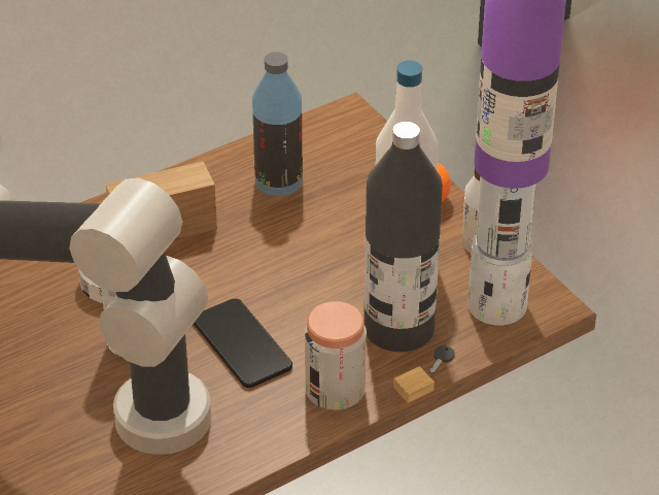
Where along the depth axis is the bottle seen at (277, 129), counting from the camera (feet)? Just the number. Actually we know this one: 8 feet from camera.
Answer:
8
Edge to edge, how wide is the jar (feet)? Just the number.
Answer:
0.2
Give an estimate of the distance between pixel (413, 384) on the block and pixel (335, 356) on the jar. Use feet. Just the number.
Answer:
0.4
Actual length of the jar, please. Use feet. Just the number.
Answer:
0.4
